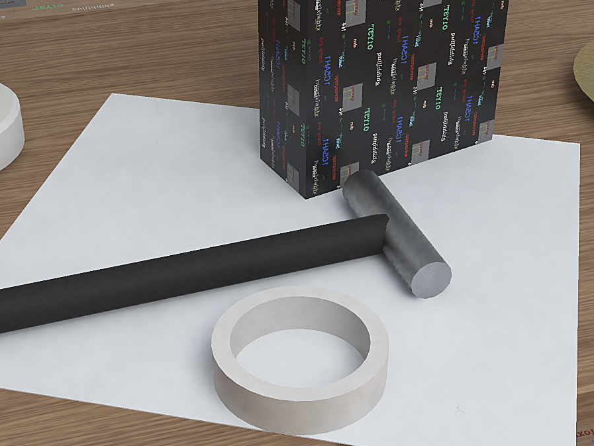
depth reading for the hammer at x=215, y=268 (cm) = 65.9
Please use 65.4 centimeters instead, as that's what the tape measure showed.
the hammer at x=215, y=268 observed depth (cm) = 65.4
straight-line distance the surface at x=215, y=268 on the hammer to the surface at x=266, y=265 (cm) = 3.1
